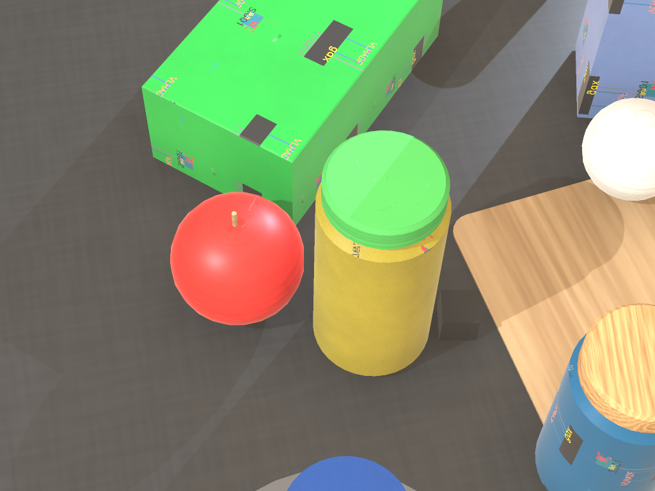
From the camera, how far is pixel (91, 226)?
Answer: roughly 686 millimetres
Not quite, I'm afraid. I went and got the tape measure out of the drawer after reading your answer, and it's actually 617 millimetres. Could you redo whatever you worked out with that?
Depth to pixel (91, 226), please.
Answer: 617 millimetres
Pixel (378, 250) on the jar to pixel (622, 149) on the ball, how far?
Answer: roughly 170 millimetres
